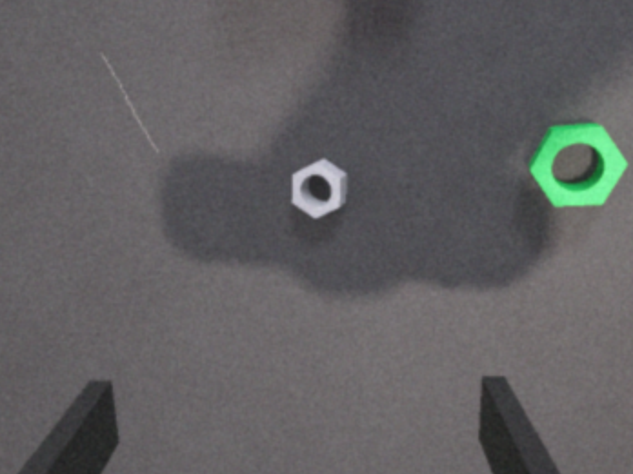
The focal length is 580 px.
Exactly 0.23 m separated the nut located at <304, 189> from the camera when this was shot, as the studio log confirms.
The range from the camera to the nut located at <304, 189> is 0.23 m.
